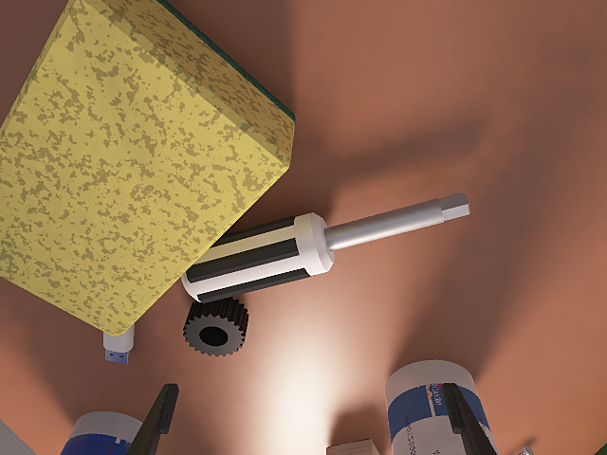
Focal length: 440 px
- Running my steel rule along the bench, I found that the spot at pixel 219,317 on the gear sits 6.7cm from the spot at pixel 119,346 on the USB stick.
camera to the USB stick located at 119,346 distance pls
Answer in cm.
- 24cm
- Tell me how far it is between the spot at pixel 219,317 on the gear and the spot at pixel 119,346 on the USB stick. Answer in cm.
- 6.7cm
